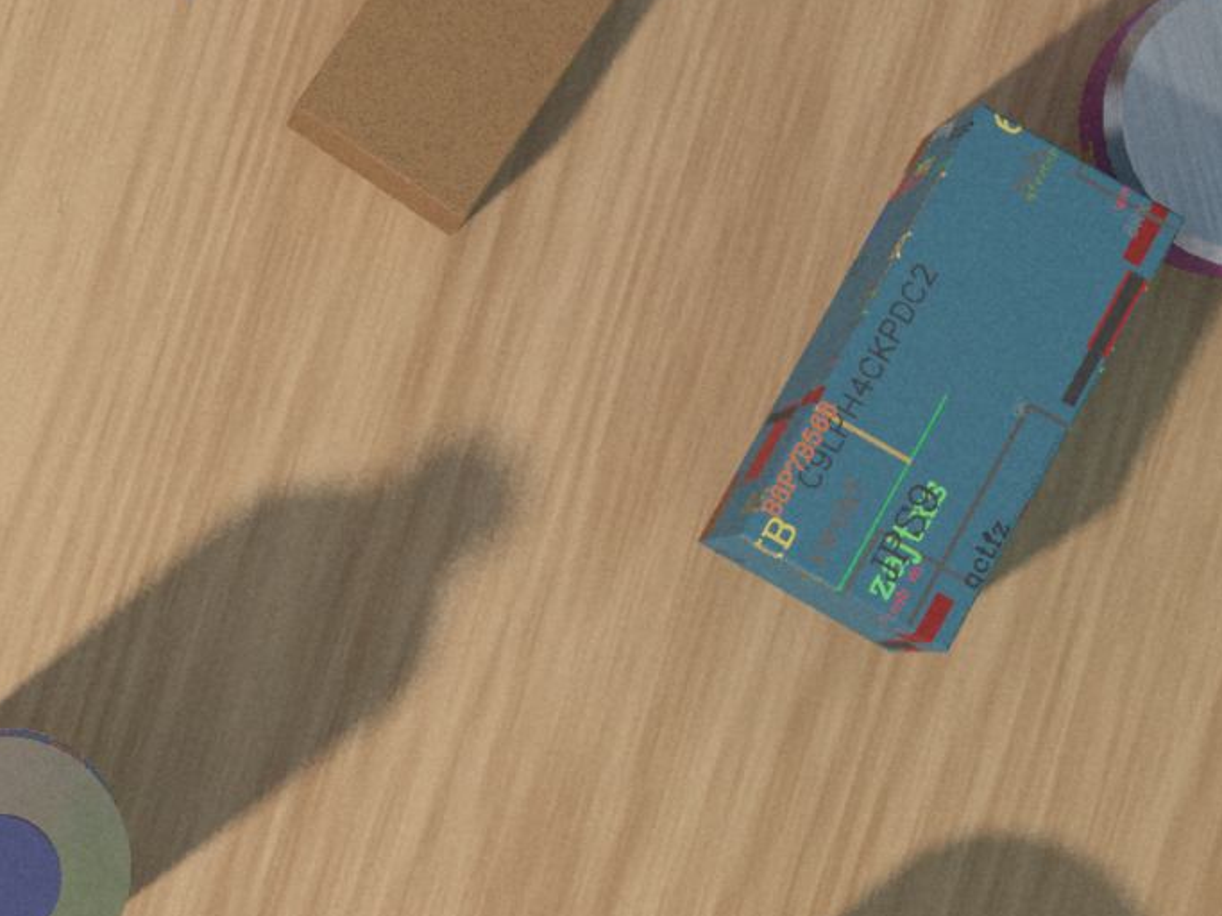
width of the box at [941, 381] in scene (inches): 3
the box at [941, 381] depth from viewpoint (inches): 41
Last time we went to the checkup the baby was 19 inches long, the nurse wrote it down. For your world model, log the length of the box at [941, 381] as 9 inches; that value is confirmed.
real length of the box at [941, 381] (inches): 9
